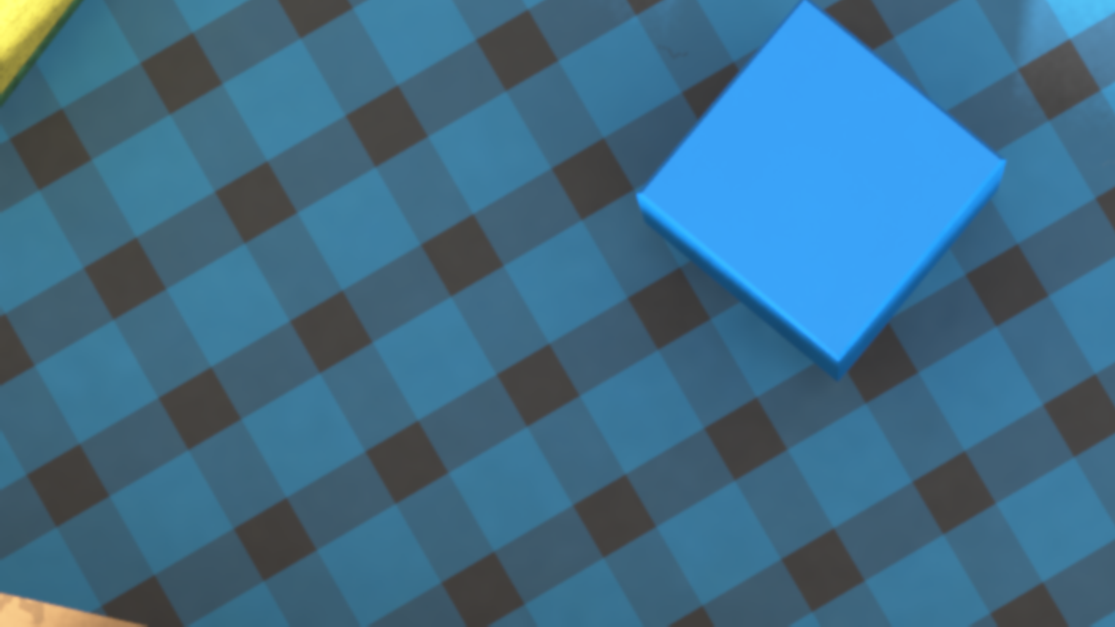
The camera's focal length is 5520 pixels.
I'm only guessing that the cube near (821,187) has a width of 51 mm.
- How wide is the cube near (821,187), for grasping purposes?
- 42 mm
